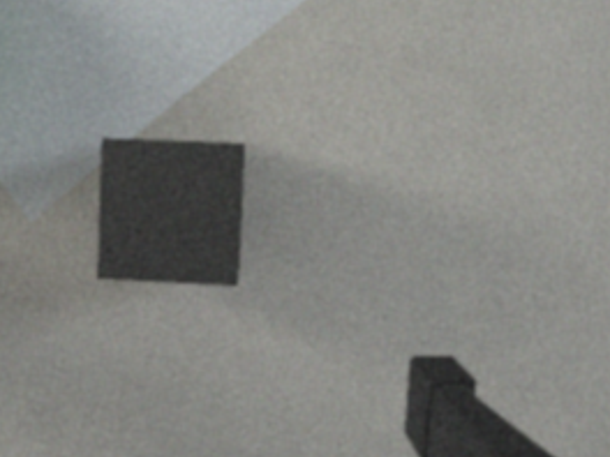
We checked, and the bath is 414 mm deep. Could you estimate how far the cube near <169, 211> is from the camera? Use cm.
around 24.1 centimeters
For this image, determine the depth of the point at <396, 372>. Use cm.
around 30.4 centimeters
